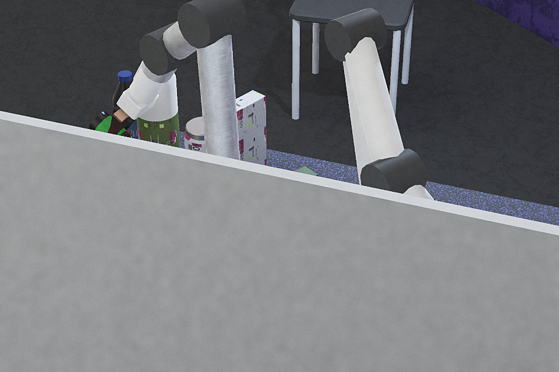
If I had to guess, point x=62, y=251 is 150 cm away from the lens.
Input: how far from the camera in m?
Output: About 1.74 m.
